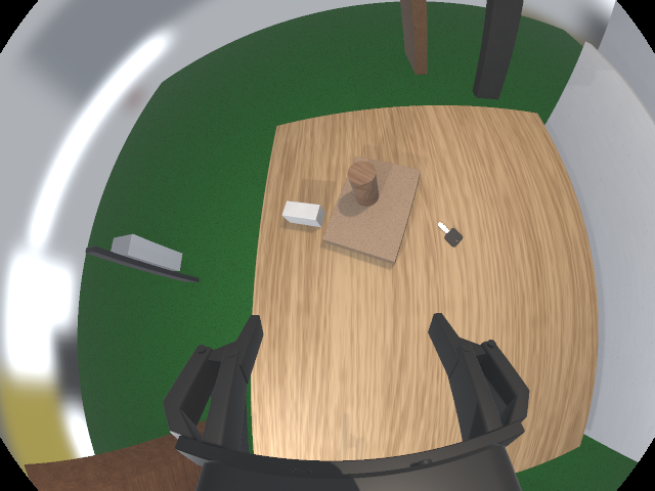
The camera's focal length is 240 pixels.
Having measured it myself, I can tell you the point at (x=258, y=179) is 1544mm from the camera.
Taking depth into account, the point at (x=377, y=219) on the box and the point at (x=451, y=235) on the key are 115mm apart.
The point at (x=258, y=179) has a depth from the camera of 1544mm.
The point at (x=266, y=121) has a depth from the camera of 1728mm.
